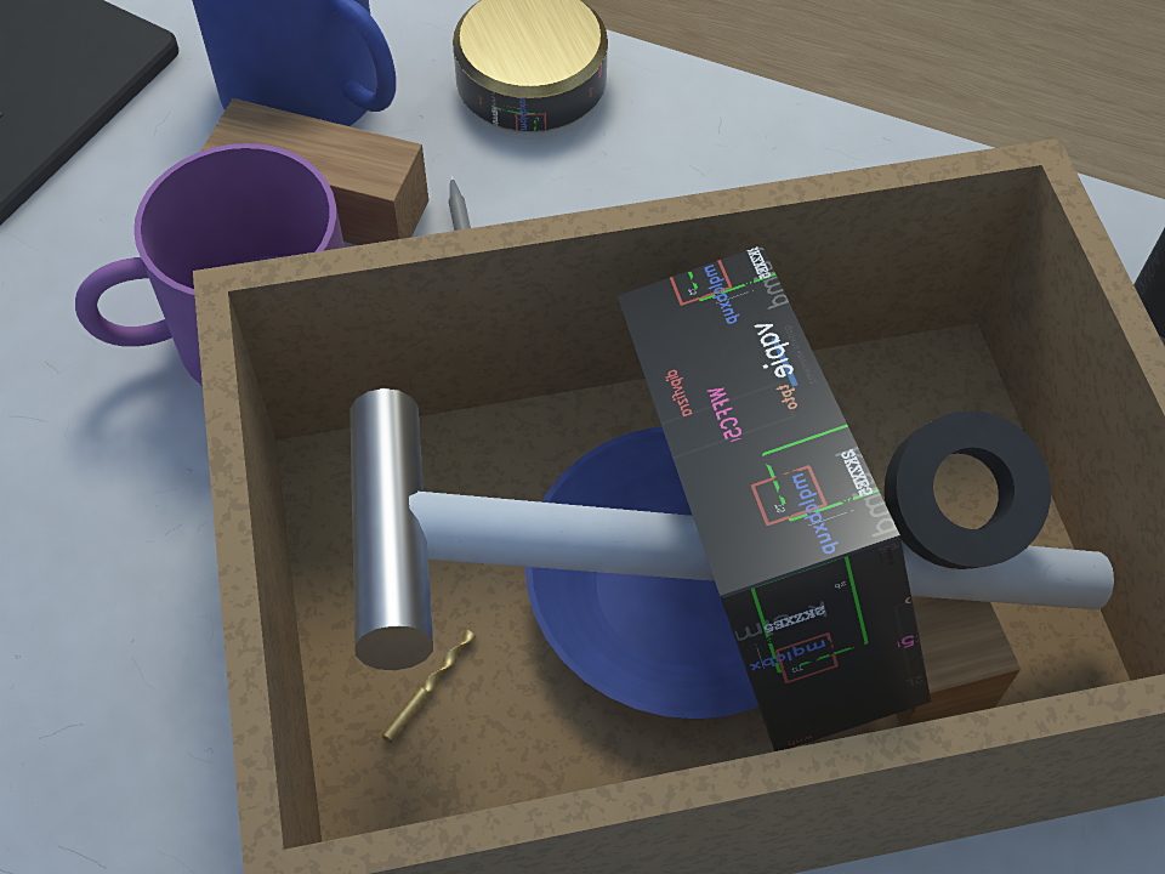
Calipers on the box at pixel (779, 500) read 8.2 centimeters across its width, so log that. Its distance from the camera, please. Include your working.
Real size = 8.2 cm (given)
Opposite edges: (696, 525), (866, 466)
Apparent size = sqrt((866 - 696)**2 + (525 - 466)**2) = 180 px
Focal length ~ 1460 px
Distance from the camera = focal length * real size / apparent size = 1460 * 8.2 / 180 = 66.5 cm
